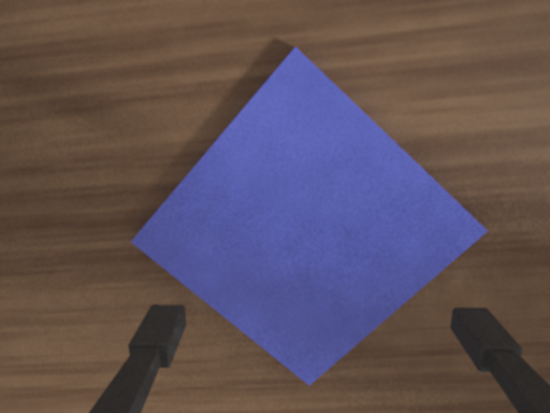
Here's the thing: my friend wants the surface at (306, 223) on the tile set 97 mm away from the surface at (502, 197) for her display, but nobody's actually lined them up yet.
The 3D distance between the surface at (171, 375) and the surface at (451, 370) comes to 127 mm.
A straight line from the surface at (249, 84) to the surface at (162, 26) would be 37 mm long.
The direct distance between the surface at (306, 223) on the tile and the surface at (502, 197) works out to 76 mm.
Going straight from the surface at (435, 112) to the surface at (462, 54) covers 21 mm.
